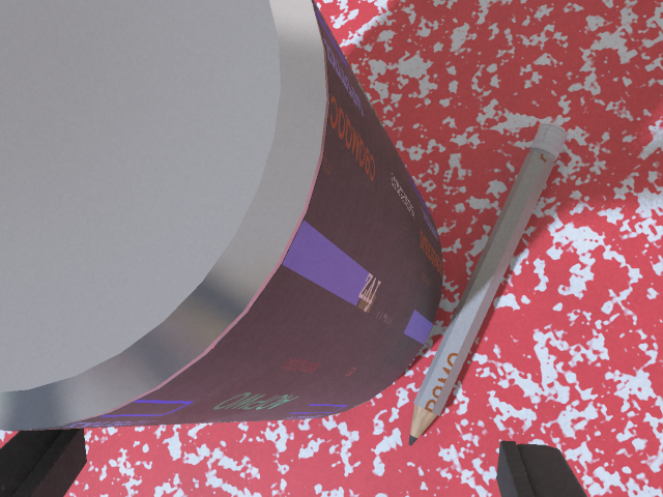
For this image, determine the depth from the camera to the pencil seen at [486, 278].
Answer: 6.6 inches
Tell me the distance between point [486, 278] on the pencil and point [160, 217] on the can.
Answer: 4.2 inches
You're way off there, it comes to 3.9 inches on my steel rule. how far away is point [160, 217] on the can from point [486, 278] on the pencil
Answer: 3.9 inches
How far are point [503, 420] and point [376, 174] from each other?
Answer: 3.2 inches
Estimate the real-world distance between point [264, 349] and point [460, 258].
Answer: 3.6 inches
